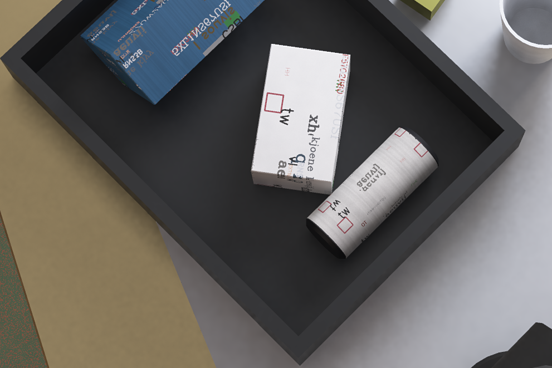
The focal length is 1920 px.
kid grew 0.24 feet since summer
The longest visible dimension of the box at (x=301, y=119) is 0.4 feet.
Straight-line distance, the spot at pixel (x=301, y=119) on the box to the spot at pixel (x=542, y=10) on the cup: 0.9 feet.
